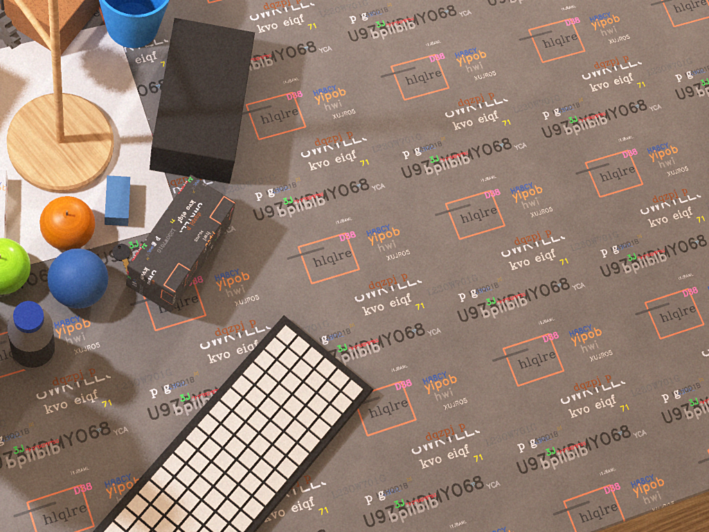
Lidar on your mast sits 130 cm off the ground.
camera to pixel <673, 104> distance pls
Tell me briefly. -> The camera is separated from pixel <673, 104> by 187 cm.
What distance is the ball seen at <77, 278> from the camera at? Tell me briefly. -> Relative to the camera, the ball seen at <77, 278> sits at a depth of 161 cm.
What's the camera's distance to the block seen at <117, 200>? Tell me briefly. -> The camera sees the block seen at <117, 200> at a depth of 169 cm.
